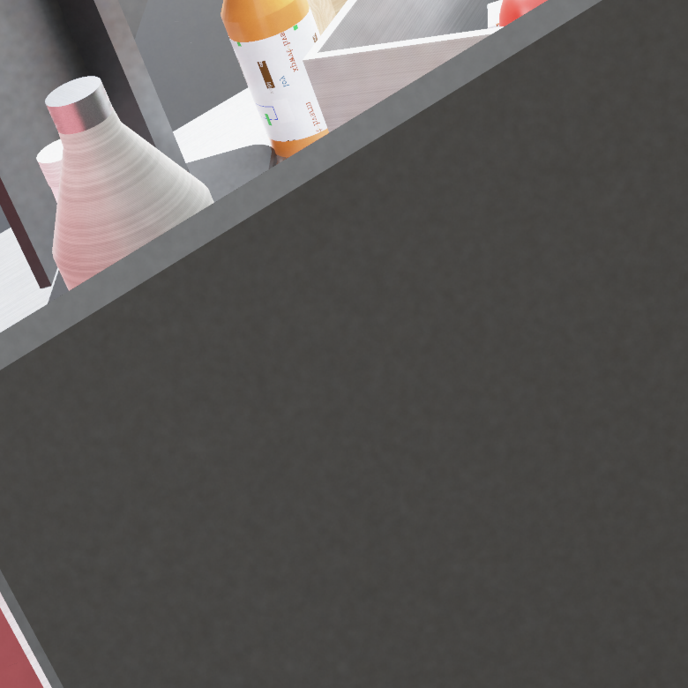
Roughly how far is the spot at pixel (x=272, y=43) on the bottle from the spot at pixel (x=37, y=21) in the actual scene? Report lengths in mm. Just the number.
235
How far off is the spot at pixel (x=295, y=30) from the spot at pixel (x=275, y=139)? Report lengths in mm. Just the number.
96
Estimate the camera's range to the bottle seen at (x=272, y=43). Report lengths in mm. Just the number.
1543
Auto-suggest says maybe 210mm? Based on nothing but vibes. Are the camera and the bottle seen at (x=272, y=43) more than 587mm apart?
yes
